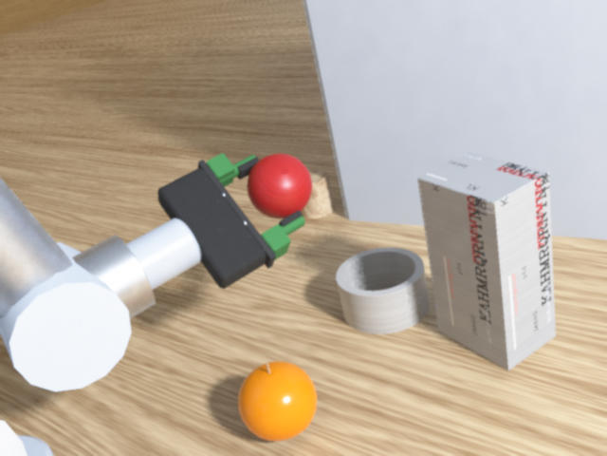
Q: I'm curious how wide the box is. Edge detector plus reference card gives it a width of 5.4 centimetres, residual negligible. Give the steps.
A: True span = 5.4 cm (from the question)
So the width is 5.4 cm.
